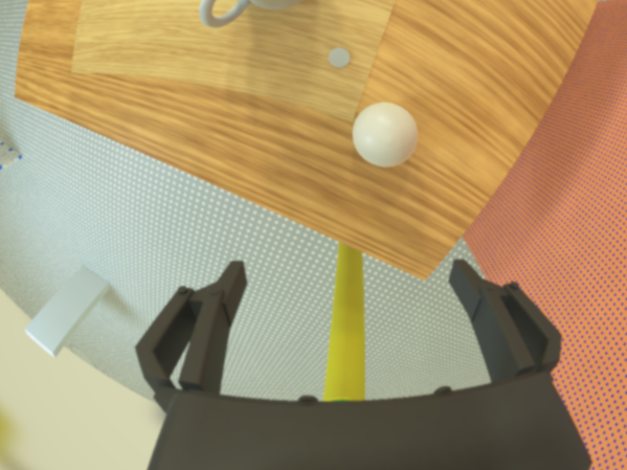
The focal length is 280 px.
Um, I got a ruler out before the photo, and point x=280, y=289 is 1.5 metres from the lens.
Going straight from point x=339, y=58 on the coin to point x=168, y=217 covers 1.386 metres.
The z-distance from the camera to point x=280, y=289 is 1.5 metres.
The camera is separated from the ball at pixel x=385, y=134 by 0.196 metres.
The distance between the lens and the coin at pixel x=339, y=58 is 0.214 metres.
